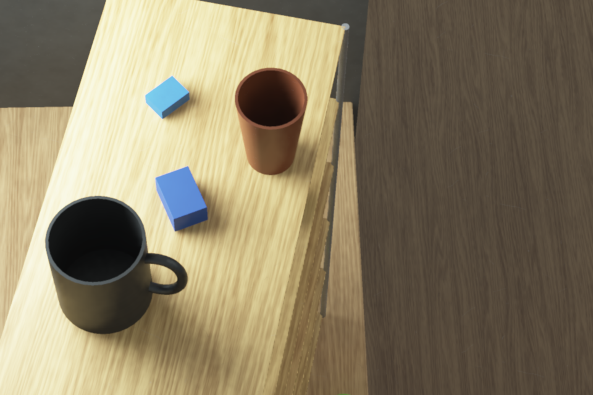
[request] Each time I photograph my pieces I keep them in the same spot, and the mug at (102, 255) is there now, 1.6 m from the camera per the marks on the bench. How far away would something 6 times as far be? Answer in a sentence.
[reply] That would be 9.6 m.
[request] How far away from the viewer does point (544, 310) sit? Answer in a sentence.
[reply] The distance between the lens and point (544, 310) is 3.45 m.
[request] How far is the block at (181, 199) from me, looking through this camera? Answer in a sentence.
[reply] The distance between the lens and the block at (181, 199) is 1.61 m.
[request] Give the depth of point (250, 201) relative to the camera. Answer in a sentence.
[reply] The z-distance from the camera to point (250, 201) is 1.64 m.
